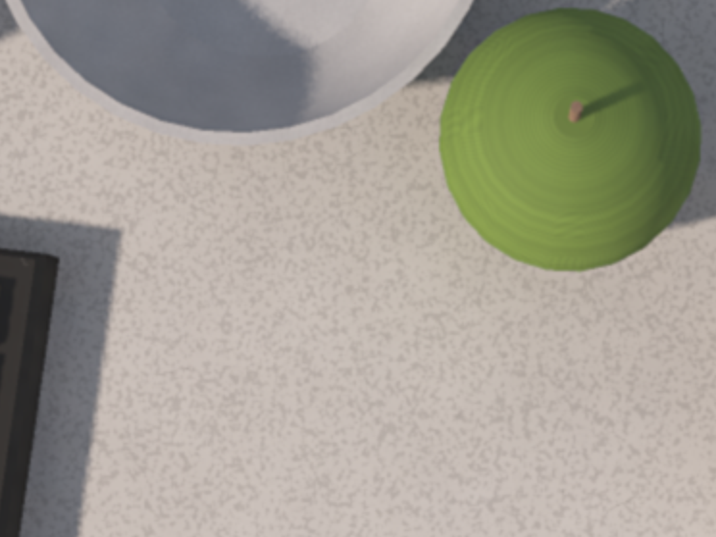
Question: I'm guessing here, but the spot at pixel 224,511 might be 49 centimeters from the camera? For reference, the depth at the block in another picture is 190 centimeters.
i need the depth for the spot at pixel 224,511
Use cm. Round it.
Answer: 36 centimeters

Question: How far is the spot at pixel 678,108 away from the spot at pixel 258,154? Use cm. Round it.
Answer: 11 centimeters

